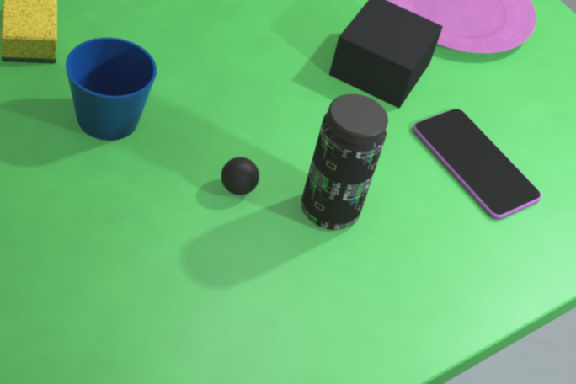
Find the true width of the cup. About 7.9 centimeters
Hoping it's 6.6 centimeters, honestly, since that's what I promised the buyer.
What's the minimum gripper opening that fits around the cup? About 7.9 centimeters
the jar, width About 6.2 centimeters
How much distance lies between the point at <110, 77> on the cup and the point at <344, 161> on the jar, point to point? About 29.6 centimeters
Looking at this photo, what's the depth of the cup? About 117.9 centimeters
